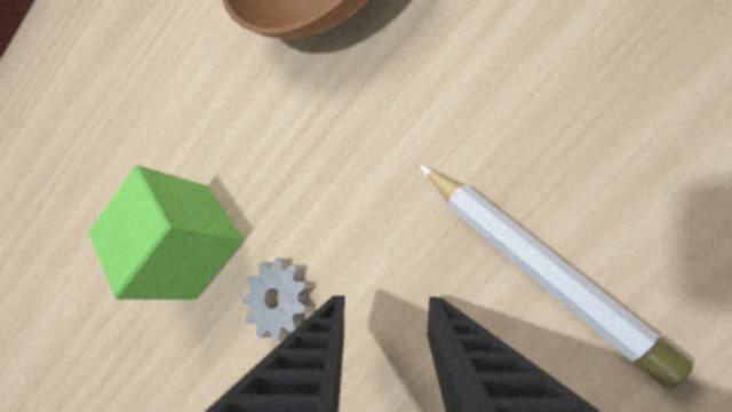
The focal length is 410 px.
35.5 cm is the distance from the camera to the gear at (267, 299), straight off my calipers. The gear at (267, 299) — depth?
35.5 cm
